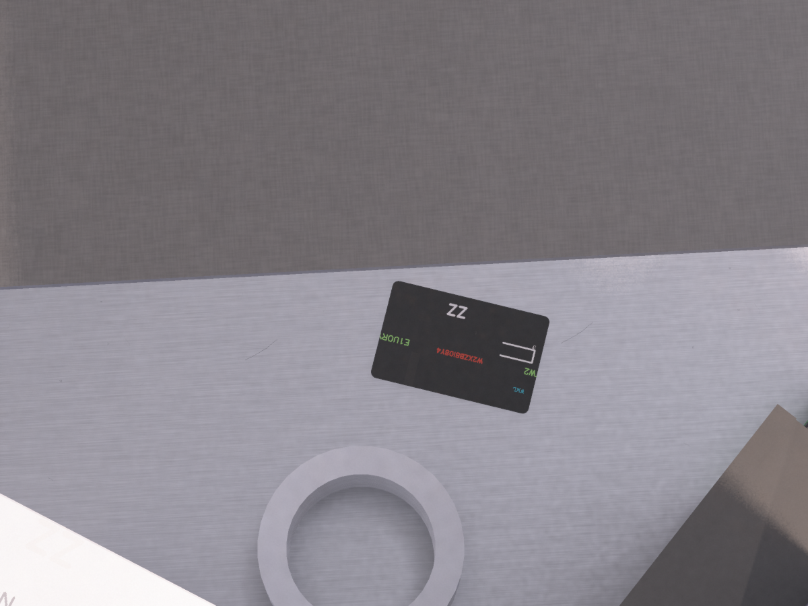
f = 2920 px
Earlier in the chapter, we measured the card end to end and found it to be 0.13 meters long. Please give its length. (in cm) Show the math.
Actual size = 13.0 cm, as given
No estimate is needed, so the answer is 13.0 cm.
